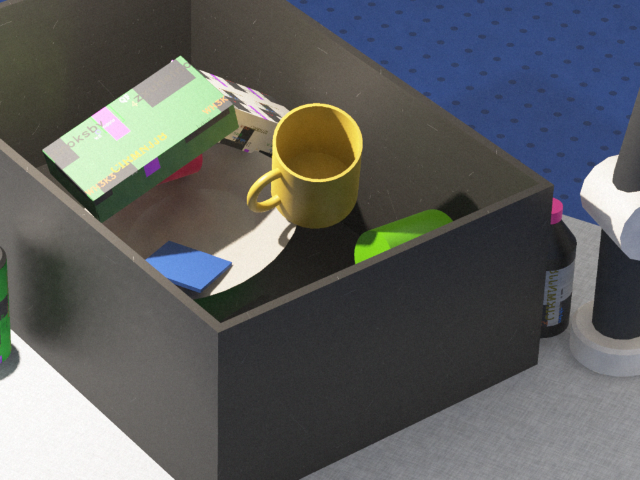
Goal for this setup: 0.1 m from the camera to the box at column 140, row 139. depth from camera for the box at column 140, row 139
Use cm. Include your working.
True size ≈ 17.9 cm
Endpoints: (67, 190), (214, 87)
Size in pixels = √((214 − 67)² + (190 − 87)²) = 179 px
Focal length ≈ 2670 px
Depth = focal length × true size / size in pixels = 2670 × 17.9 / 179 = 267.0 cm
